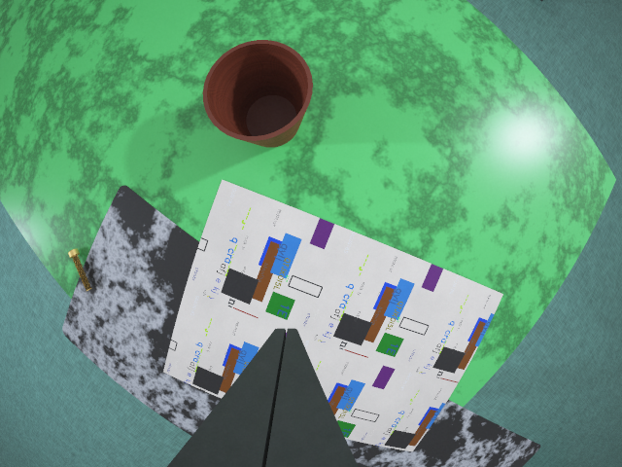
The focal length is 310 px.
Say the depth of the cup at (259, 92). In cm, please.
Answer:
24.7 cm
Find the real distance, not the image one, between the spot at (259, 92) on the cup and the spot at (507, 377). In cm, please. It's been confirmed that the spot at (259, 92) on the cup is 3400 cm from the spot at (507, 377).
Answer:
I think there's been a mix-up: it looks like 129.1 cm, not 3400 cm.
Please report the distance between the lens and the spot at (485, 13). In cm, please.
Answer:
84.8 cm
